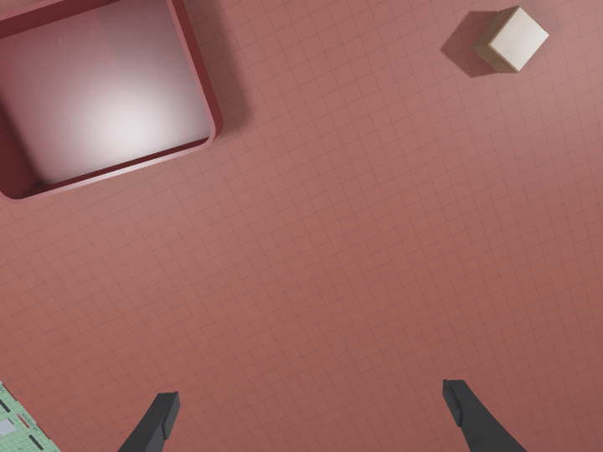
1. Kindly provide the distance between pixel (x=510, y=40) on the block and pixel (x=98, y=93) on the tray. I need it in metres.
Around 0.32 metres.
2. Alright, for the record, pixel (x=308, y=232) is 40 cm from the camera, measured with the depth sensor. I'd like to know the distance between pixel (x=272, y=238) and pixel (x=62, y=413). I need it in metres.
It comes to 0.289 metres.
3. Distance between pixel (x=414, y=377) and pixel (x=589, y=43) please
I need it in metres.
Straight line: 0.344 metres.
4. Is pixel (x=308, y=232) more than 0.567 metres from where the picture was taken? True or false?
False.
